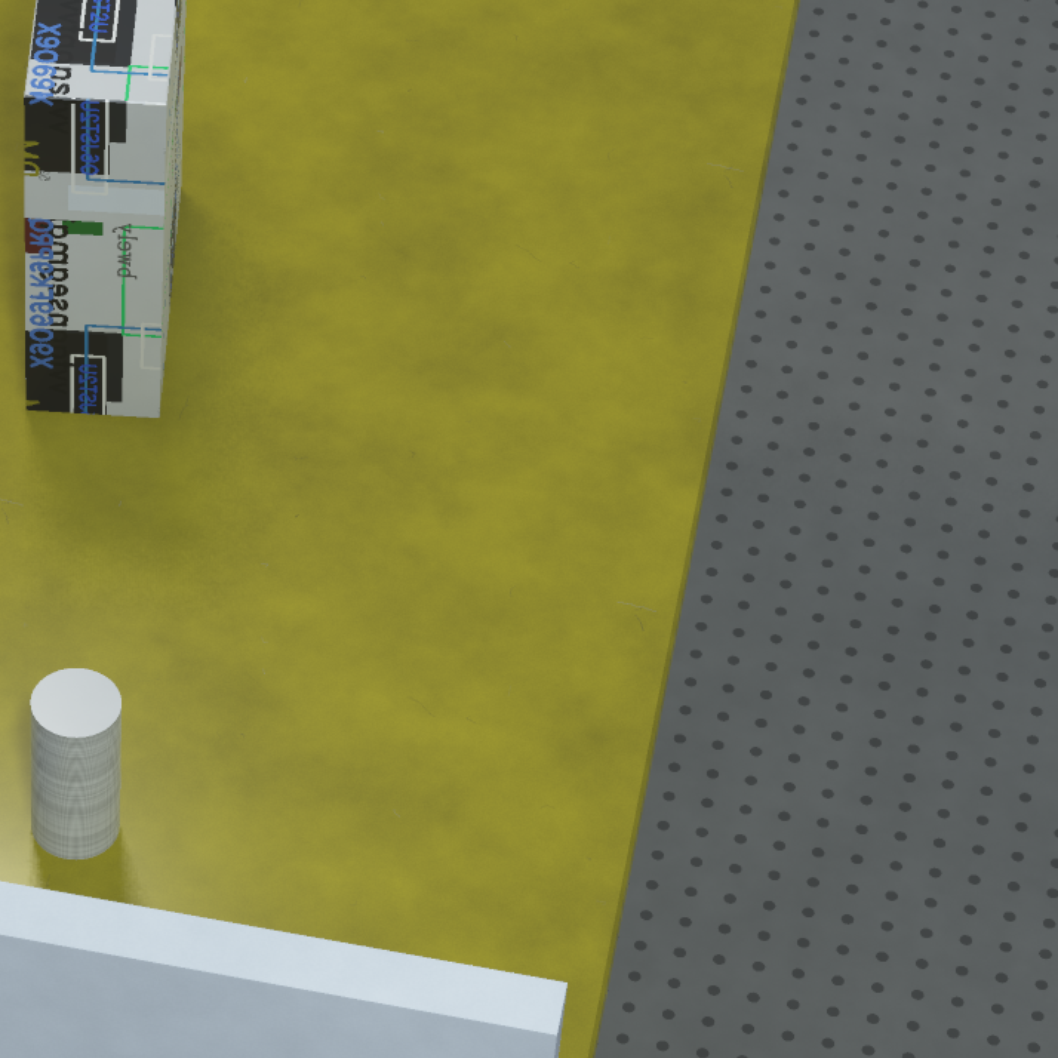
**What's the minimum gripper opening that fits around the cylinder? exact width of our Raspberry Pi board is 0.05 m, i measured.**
0.04 m

